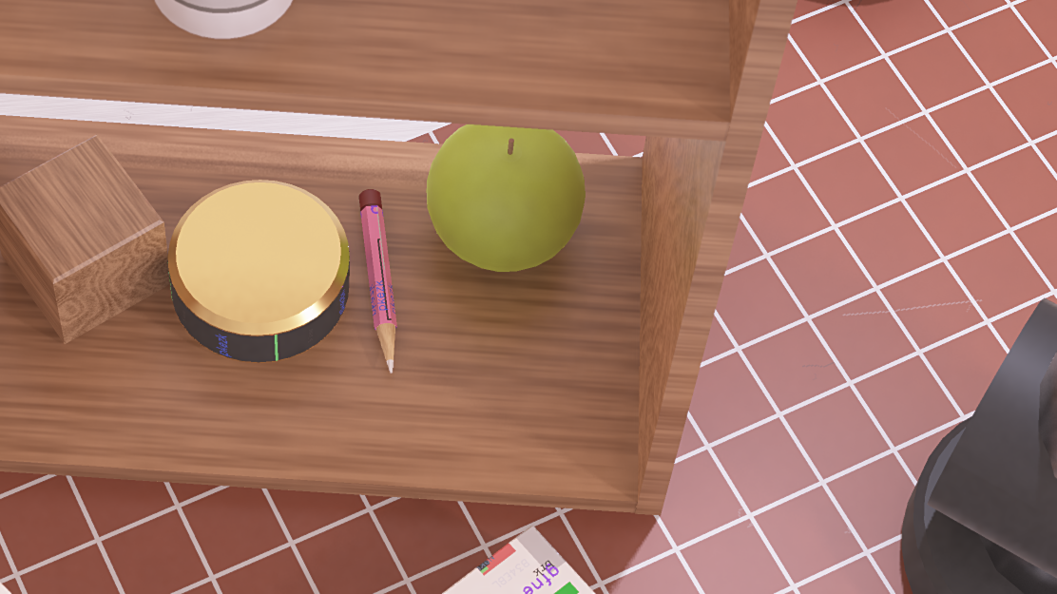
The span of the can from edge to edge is 84 mm.
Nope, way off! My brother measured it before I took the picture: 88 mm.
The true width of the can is 88 mm.
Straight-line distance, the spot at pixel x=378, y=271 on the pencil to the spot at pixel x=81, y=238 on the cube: 152 mm.
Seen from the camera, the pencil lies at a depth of 1219 mm.
